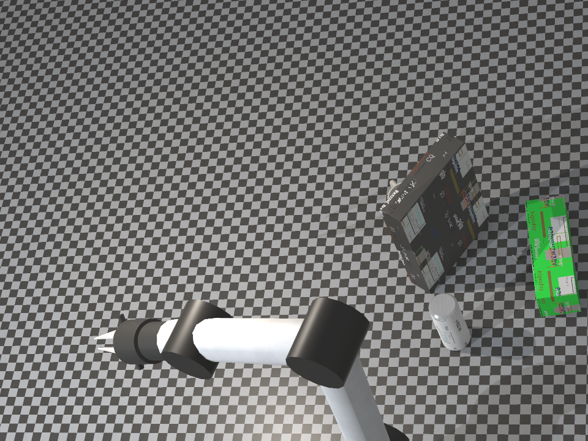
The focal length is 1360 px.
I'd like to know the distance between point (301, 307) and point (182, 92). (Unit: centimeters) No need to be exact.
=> Close to 65cm.
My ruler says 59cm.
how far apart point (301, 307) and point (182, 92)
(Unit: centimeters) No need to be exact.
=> The stated value is 59cm.
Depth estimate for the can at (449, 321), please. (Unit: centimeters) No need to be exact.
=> 219cm from the camera.
